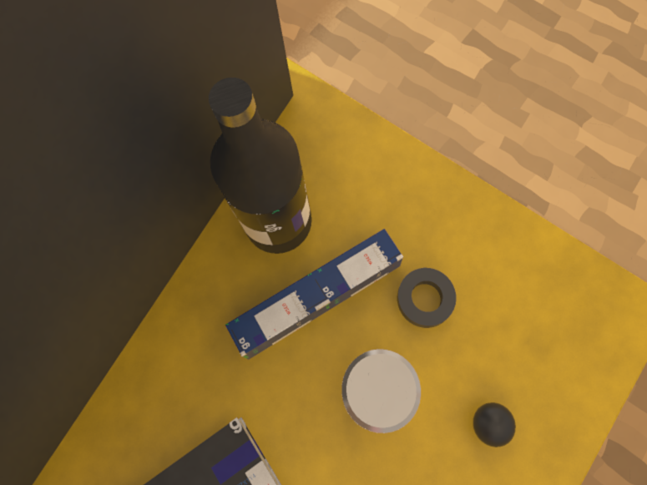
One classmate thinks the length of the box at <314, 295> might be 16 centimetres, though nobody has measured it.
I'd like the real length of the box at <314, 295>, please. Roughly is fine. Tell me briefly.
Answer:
Along its longest axis, the box at <314, 295> measures 19 centimetres.
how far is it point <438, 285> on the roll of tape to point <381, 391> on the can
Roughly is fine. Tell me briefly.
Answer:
Point <438, 285> on the roll of tape and point <381, 391> on the can are 16 centimetres apart.
